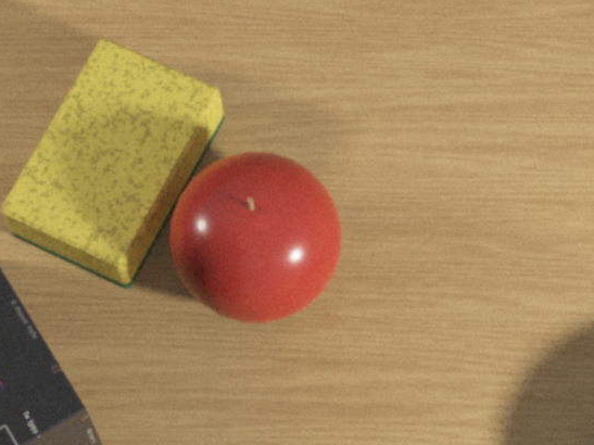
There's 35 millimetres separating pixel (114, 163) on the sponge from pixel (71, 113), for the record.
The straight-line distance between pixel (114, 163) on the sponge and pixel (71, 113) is 35 millimetres.
